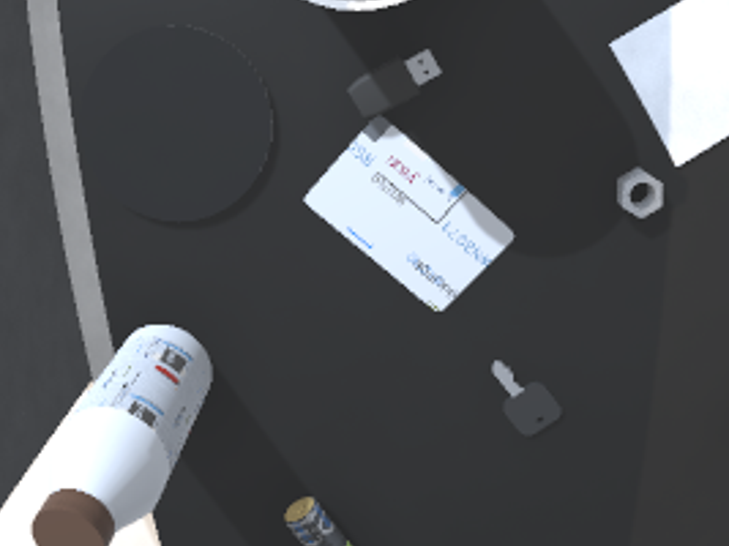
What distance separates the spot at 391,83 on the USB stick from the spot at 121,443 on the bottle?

About 18.7 cm

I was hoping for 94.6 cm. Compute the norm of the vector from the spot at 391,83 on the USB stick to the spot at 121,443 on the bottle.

About 18.7 cm

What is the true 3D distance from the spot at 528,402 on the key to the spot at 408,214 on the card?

About 11.7 cm

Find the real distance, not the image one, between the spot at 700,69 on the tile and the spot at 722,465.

About 22.2 cm

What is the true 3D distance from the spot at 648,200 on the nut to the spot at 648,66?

About 6.2 cm

